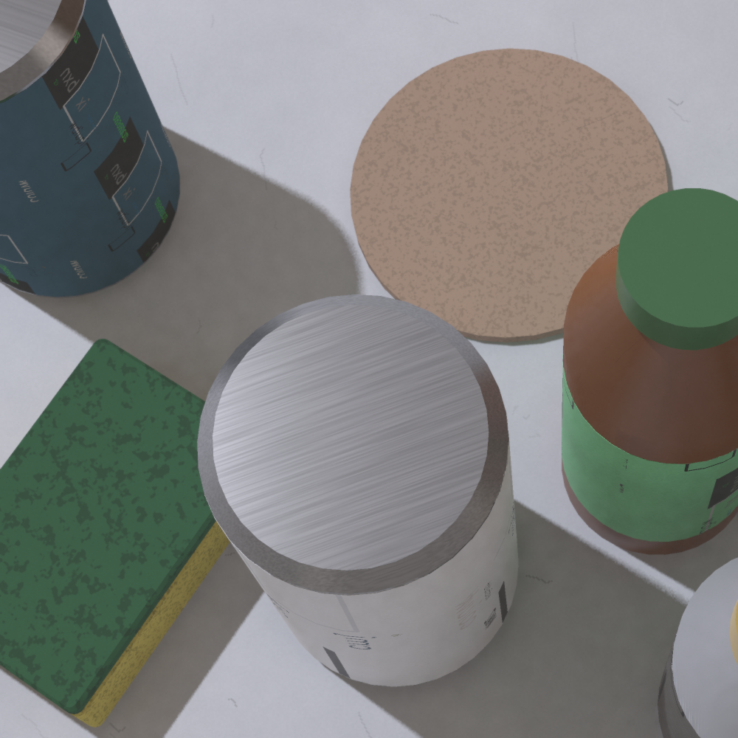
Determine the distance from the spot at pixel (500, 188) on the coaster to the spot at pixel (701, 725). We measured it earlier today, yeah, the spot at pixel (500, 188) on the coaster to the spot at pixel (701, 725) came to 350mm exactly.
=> 350mm.
